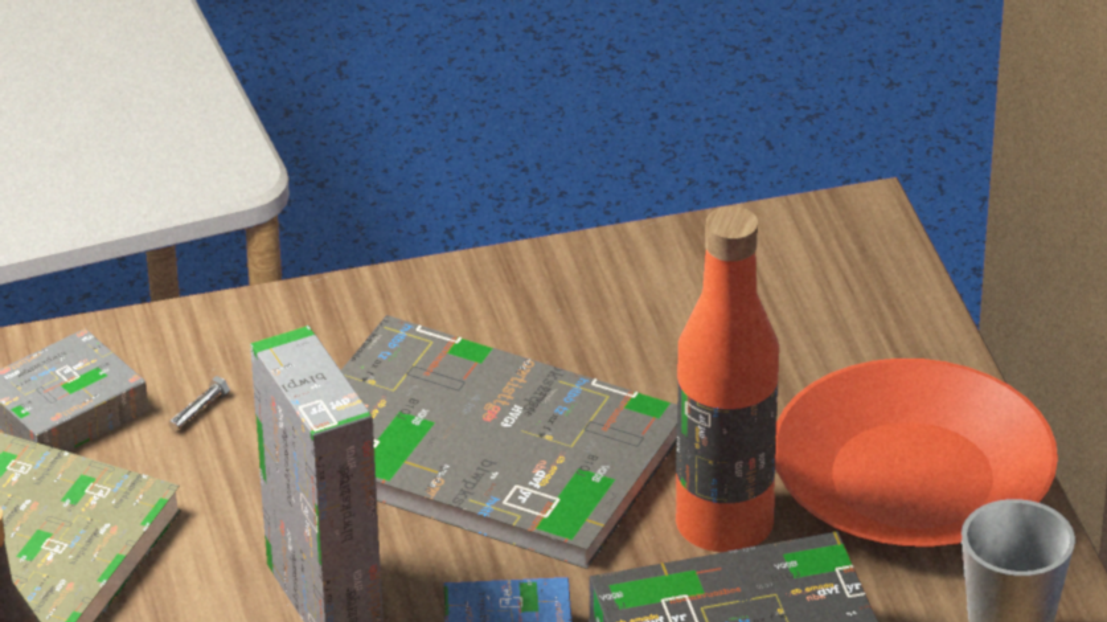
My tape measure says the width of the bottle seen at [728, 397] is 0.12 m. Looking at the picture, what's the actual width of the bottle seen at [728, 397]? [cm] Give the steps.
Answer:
True size ≈ 12.0 cm (your figure)
There's nothing to calculate: the width is 12.0 cm.
